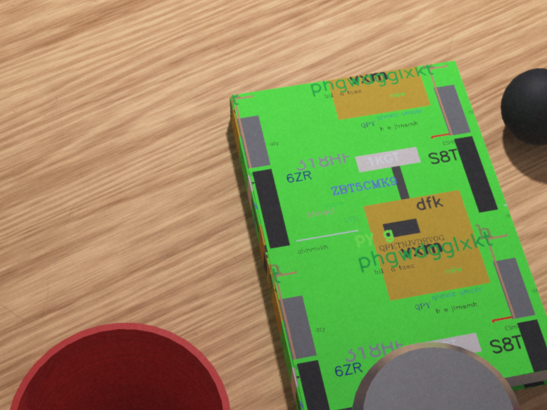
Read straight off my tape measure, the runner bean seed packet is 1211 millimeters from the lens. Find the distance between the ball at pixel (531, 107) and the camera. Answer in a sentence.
It's about 612 millimeters away.
